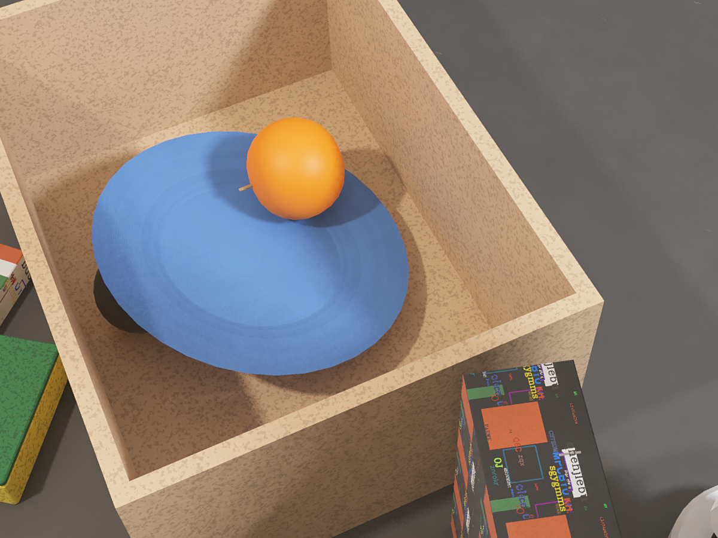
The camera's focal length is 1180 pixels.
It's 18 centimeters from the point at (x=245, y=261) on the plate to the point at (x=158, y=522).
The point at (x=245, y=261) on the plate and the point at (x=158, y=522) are 18 centimeters apart.
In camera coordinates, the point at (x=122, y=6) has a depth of 63 centimeters.
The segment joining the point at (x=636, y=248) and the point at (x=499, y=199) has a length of 15 centimeters.
